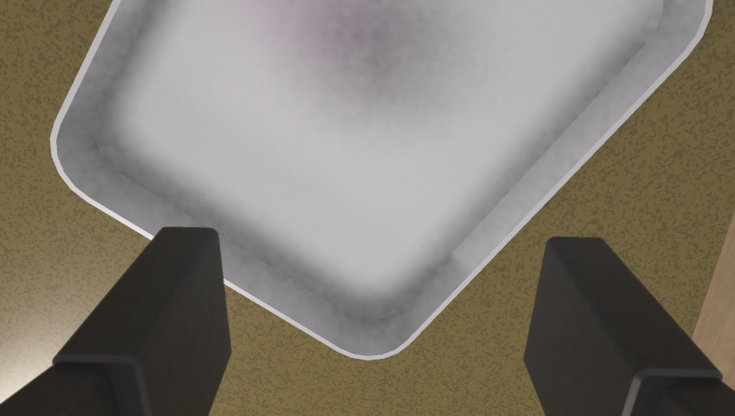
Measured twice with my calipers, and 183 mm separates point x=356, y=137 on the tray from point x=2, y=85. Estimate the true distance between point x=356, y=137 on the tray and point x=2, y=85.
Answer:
Based on your figure, 183 mm.
